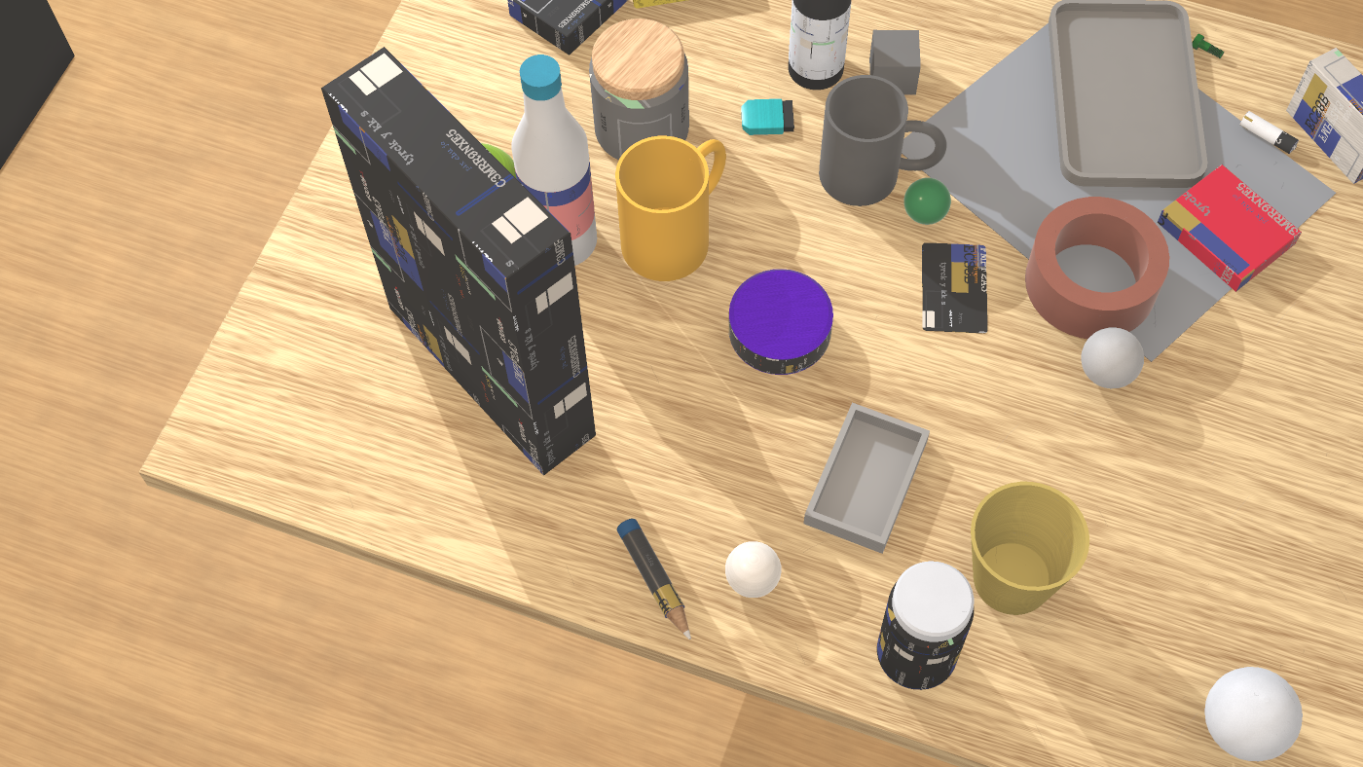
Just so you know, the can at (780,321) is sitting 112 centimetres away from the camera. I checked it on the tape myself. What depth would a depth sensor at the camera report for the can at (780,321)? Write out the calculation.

Depth = 112.0 cm (your figure)
There's nothing to calculate: the depth is 112.0 cm.
